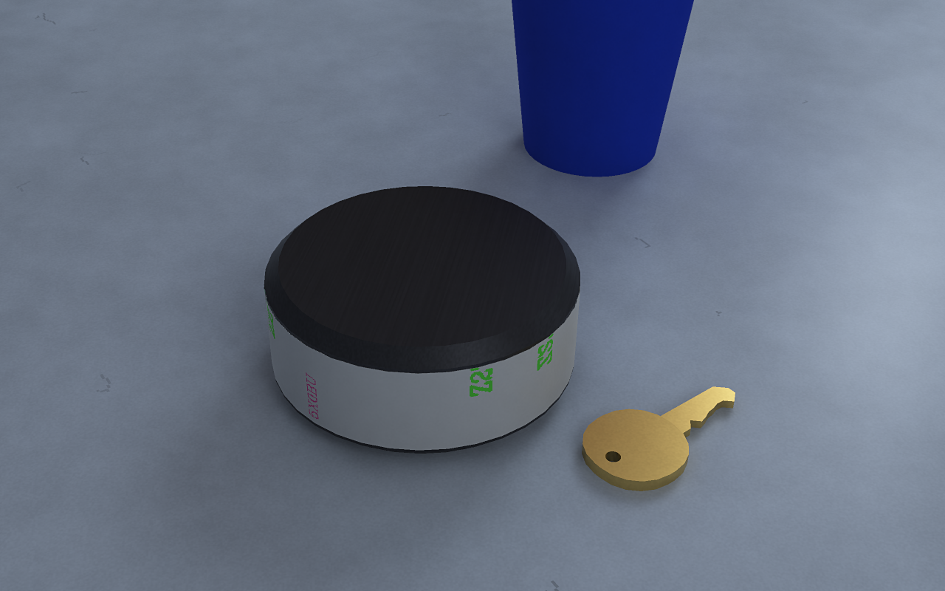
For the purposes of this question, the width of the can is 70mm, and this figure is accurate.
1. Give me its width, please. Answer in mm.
70mm
